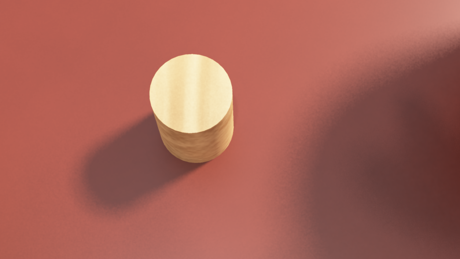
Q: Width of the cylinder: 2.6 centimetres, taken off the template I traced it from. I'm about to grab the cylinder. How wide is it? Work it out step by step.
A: Real span = 2.6 cm (given)
There's nothing to calculate: the width is 2.6 cm.
